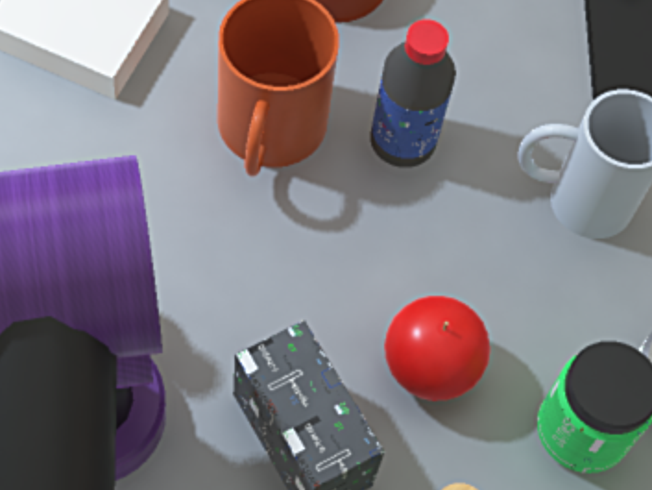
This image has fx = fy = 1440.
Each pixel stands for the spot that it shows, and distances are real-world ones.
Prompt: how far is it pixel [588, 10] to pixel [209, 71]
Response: Roughly 32.3 centimeters

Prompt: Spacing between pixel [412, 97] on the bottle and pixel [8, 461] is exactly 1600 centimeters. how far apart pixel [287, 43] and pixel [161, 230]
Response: Roughly 17.8 centimeters

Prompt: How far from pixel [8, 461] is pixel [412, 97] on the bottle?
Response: I think there's been a mix-up: it looks like 58.4 centimeters, not 1600 centimeters.

